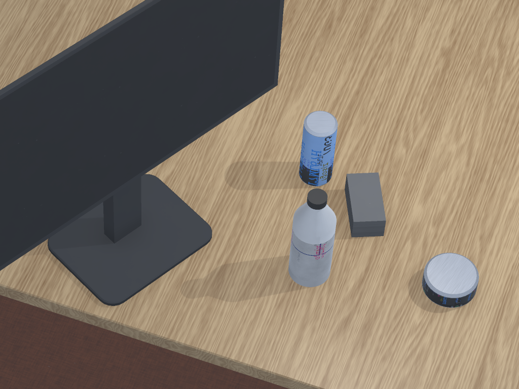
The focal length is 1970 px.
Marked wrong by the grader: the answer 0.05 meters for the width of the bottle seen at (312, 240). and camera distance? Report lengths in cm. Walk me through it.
True size ≈ 6.5 cm
Edge pixels: (291, 235), (334, 239)
Size in the image = √((334 − 291)² + (239 − 235)²) = 43 px
Depth = focal length × true size ÷ size in the image = 1970 × 6.5 ÷ 43 = 297.8 cm
